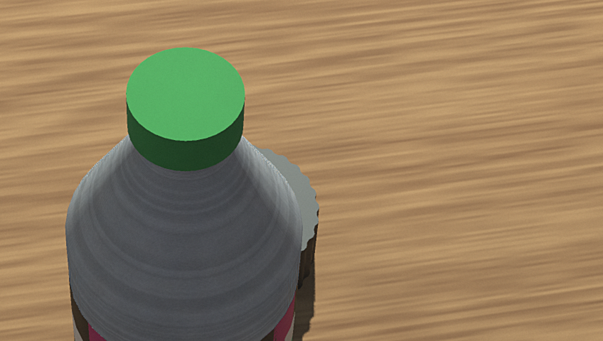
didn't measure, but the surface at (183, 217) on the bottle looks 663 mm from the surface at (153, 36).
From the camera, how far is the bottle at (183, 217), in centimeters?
46.5 centimeters
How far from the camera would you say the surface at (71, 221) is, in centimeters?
49.4 centimeters
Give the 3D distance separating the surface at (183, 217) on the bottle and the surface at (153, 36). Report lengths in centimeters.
26.4 centimeters
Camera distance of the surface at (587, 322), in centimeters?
65.2 centimeters
